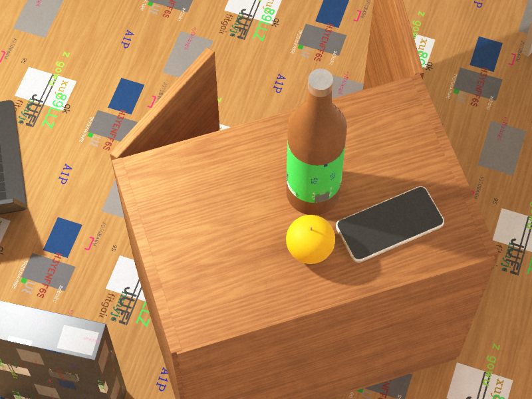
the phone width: 0.07 m
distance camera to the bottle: 1.67 m
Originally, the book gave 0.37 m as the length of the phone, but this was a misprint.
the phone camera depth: 1.82 m
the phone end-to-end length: 0.14 m
